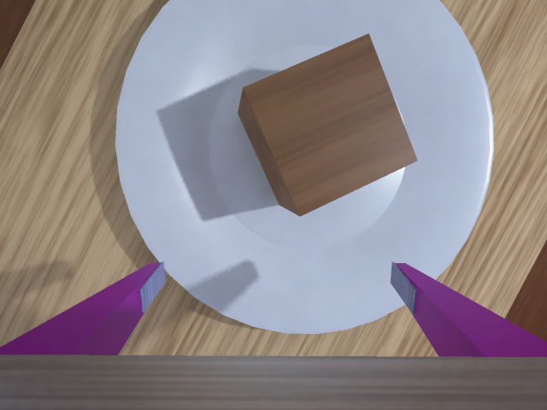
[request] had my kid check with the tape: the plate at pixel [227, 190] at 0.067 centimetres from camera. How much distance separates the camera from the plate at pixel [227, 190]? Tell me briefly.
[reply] I think there's been a mix-up: it looks like 19.9 centimetres, not 0.067 centimetres.
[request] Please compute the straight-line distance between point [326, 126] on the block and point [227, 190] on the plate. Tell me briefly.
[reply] That's roughly 7.7 centimetres.
